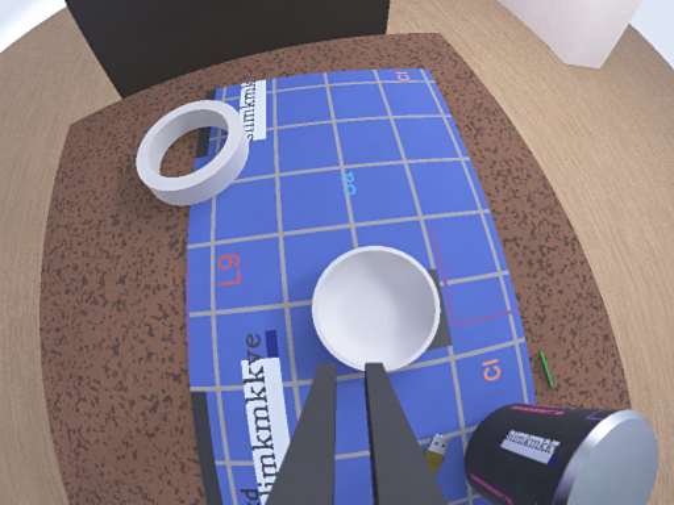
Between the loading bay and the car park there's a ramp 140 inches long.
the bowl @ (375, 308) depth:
8 inches
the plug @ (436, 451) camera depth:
7 inches
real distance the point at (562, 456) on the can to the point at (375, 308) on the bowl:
6 inches
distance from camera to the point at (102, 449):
7 inches
